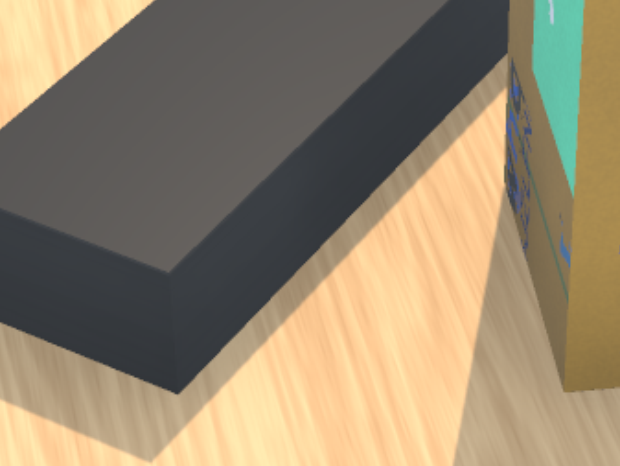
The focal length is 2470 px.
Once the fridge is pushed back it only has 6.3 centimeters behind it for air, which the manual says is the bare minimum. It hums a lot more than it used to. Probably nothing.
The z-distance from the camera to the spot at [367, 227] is 42.6 centimeters.
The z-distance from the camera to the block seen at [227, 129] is 40.7 centimeters.
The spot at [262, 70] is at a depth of 42 centimeters.
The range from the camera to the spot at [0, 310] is 40.6 centimeters.
